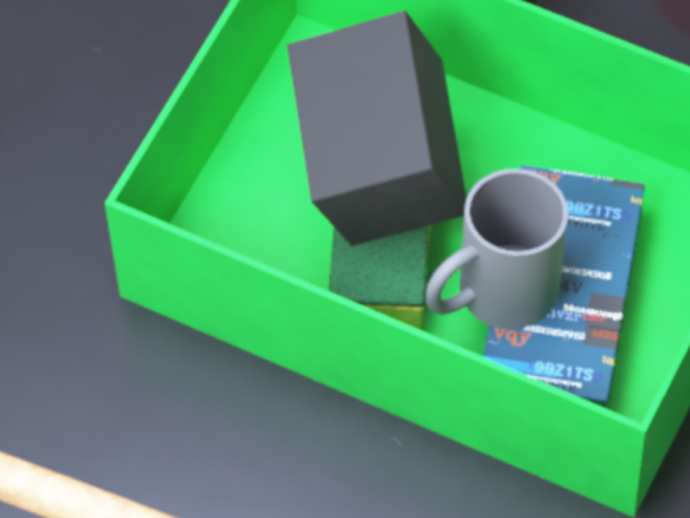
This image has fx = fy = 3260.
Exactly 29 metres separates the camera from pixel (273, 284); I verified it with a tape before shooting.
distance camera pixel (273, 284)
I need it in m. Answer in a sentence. Roughly 2.08 metres. The 29 metres figure must have the wrong number or unit.
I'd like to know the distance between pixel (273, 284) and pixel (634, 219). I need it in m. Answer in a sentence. That's roughly 0.26 metres.
